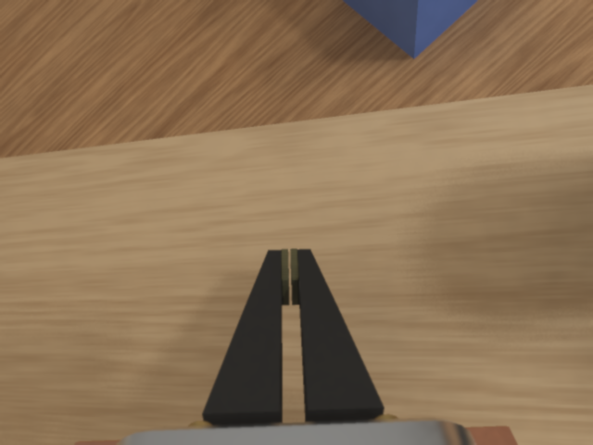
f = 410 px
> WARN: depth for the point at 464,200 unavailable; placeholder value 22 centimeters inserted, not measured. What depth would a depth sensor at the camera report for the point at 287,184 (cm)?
I'd estimate 18.8 centimeters.
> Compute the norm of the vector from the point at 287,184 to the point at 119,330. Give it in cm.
They're about 10.5 centimeters apart.
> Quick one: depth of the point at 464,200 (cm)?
The point at 464,200 sits about 16.8 centimeters away.
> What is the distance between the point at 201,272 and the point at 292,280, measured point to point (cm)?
It comes to 7.7 centimeters.
